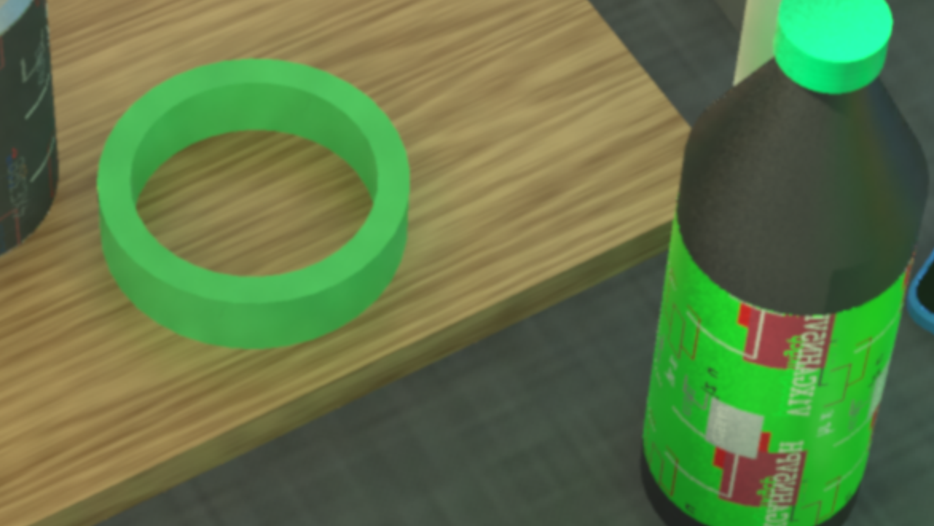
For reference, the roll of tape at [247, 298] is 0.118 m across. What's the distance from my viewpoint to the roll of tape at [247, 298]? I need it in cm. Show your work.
Physical size = 11.8 cm (given)
Opposite edges: (99, 204), (407, 204)
Apparent size = 407 - 99 = 308 px
Focal length ≈ 3530 px
Depth = focal length · physical size / apparent size = 3530 · 11.8 / 308 = 135.2 cm
